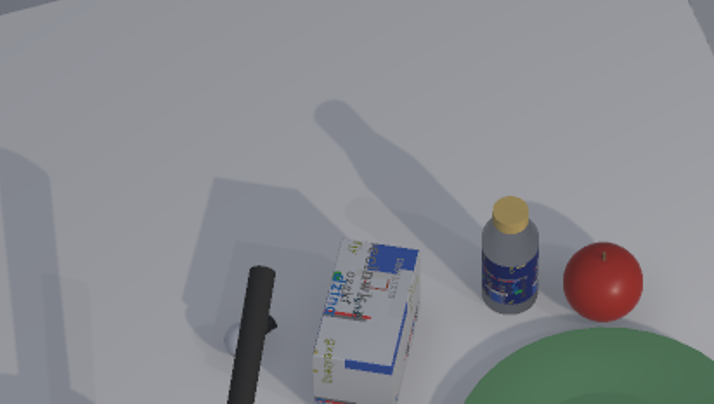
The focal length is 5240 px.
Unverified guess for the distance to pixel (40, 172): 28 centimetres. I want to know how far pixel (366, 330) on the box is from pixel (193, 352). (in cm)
17 centimetres

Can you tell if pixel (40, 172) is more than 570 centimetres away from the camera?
No

